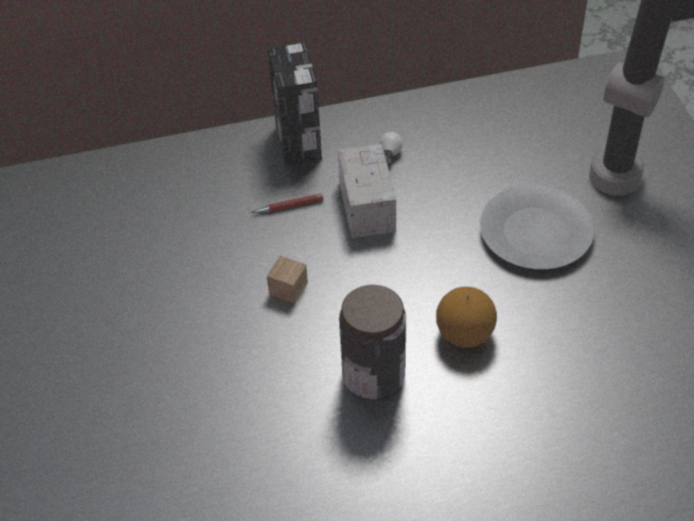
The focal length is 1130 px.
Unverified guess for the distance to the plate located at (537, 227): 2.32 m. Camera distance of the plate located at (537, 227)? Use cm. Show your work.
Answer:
Actual span: about 16.8 cm
Endpoints: (480, 227), (593, 227)
Span in pixels = 593 - 480 = 113 px
Distance = focal length * actual span / span in pixels = 1130 * 16.8 / 113 = 168.0 cm
